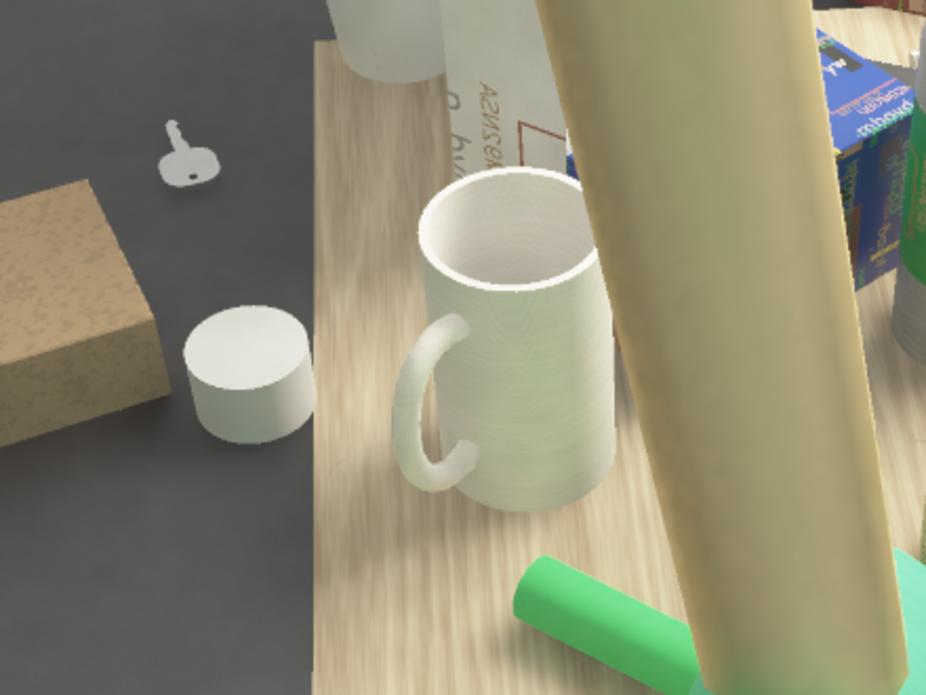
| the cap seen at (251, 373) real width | 45 millimetres |
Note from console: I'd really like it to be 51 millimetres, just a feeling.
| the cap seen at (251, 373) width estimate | 45 millimetres |
